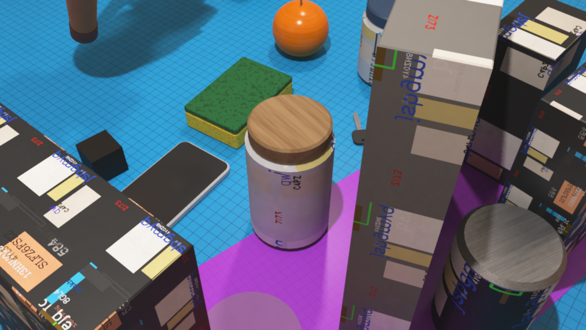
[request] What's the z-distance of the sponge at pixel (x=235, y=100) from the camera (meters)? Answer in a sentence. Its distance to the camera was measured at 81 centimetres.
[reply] The depth at the sponge at pixel (x=235, y=100) is 0.81 metres.
